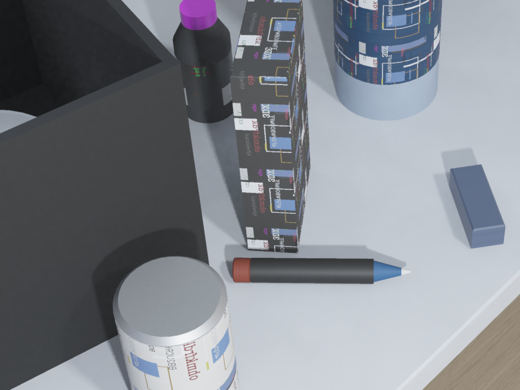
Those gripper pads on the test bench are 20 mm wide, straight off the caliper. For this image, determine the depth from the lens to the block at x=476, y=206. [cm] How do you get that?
Actual size: about 2.8 cm
Edge pixels: (458, 212), (494, 200)
Apparent size = sqrt((494 - 458)^2 + (212 - 200)^2) = 38 px
Focal length: about 1220 px
Depth = focal length * actual size / apparent size = 1220 * 2.8 / 38 = 89.9 cm
